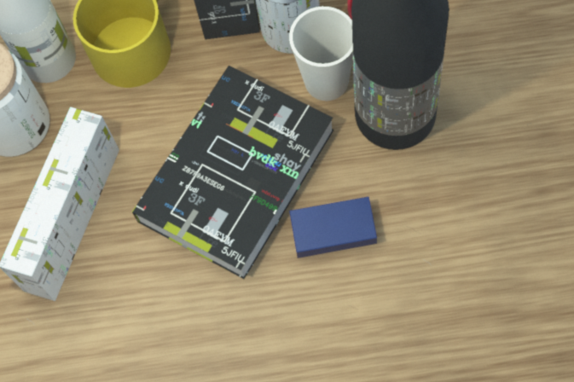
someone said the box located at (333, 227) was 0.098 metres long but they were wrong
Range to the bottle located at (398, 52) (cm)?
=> 104.8 centimeters
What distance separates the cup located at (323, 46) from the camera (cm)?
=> 126.8 centimeters
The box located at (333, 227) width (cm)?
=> 4.8 centimeters
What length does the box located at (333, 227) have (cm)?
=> 8.1 centimeters
